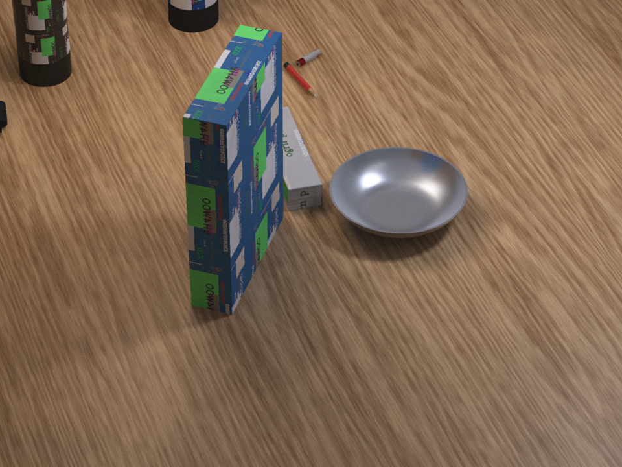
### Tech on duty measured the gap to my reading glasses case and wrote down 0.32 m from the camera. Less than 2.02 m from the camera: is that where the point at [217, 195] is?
No.

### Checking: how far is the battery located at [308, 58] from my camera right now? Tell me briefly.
The z-distance from the camera to the battery located at [308, 58] is 3 m.

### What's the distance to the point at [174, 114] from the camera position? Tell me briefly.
Relative to the camera, the point at [174, 114] sits at a depth of 2.91 m.

